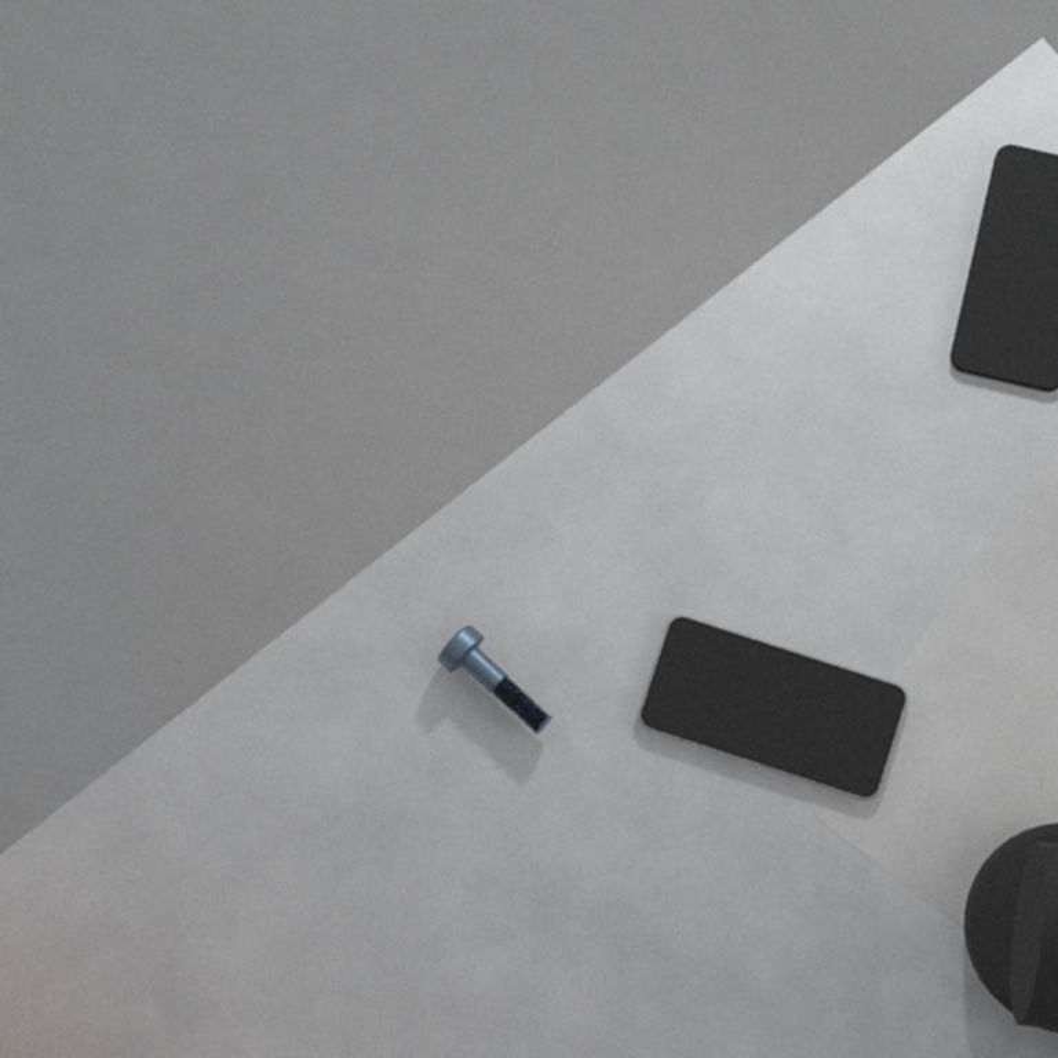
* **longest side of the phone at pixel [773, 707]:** 0.16m
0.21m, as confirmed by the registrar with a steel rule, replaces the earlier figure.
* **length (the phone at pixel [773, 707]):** 0.21m
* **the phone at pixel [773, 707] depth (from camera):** 1.67m
